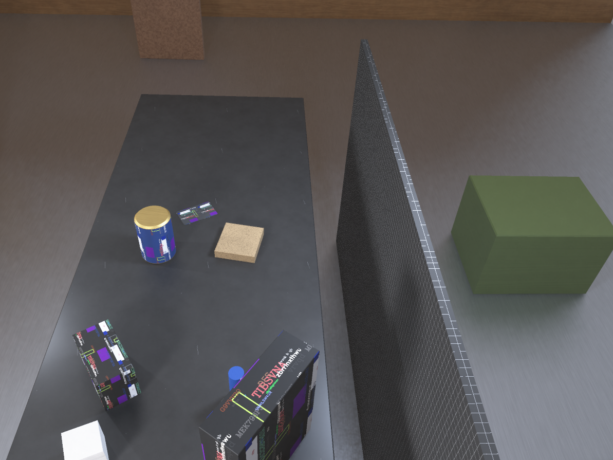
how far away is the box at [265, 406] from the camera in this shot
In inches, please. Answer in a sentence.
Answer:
I'd say 26.7 inches.
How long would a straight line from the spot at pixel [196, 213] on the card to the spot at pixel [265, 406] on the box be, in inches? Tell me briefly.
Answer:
27.4 inches or so.
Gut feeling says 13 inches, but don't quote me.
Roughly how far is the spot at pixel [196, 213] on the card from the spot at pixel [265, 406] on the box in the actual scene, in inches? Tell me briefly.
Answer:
About 27.4 inches, straight-line.
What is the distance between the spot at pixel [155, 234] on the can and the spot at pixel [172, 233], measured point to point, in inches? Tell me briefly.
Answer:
Around 1.9 inches.
